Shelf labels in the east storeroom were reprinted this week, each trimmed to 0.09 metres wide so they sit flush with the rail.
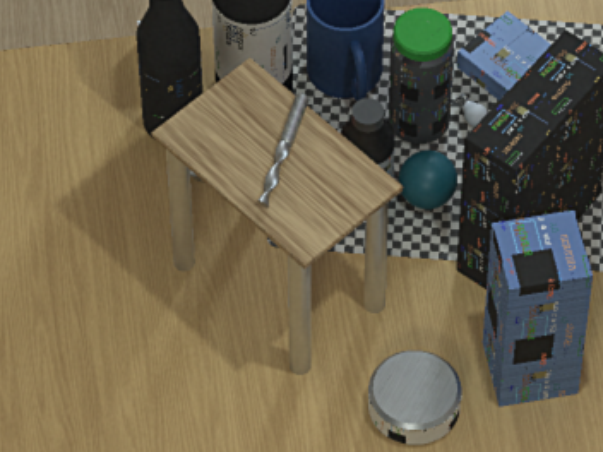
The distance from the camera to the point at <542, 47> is 3.17 metres.
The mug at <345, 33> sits 3.09 metres from the camera.
